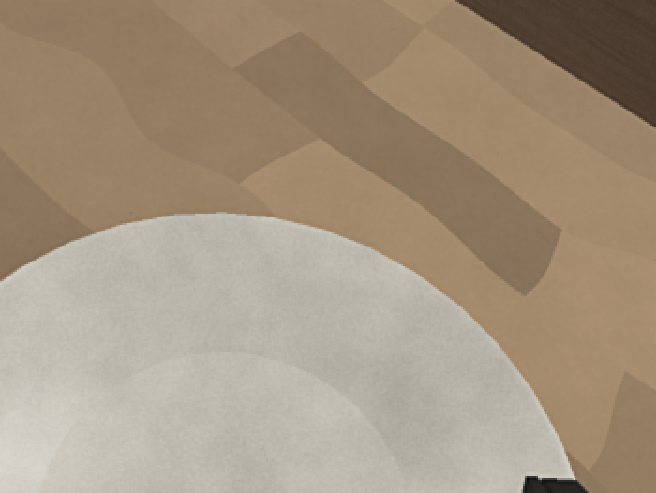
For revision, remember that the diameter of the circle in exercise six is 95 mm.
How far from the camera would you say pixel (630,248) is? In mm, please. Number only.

287

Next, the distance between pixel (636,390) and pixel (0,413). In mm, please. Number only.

210

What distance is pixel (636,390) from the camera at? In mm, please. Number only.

248

